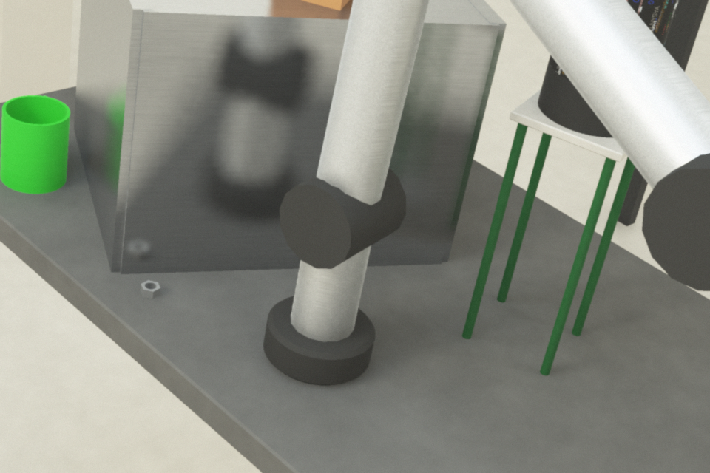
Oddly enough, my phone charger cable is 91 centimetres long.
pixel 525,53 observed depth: 397.7 centimetres.
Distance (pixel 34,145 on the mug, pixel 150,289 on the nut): 21 centimetres.
